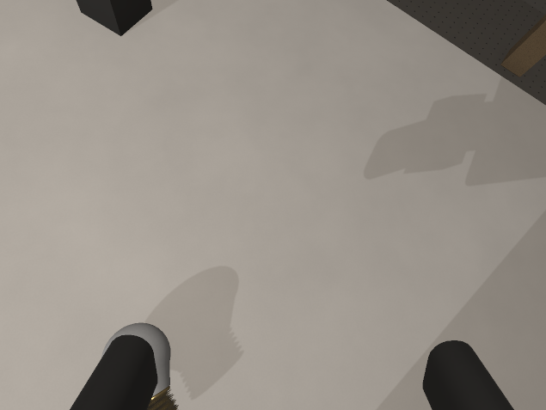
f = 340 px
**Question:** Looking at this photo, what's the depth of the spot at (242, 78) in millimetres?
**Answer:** 264

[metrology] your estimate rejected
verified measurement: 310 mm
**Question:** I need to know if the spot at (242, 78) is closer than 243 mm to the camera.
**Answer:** No.

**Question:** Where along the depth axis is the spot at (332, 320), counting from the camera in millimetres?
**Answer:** 245

